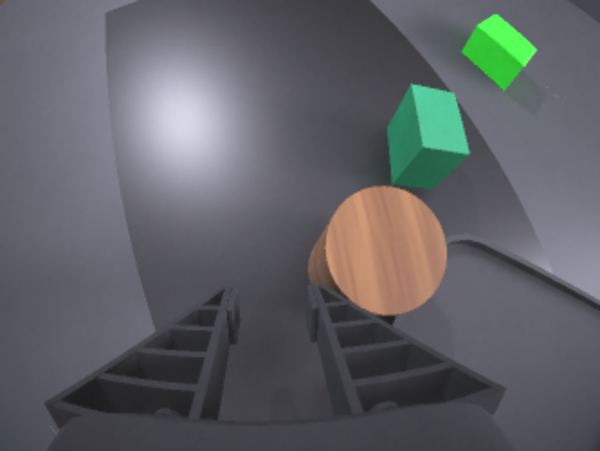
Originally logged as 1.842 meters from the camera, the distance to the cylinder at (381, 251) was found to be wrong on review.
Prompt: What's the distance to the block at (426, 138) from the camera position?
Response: About 0.149 meters

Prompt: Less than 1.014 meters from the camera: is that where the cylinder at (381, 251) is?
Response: Yes

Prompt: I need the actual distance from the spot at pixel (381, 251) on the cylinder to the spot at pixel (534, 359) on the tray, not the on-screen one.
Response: About 0.161 meters

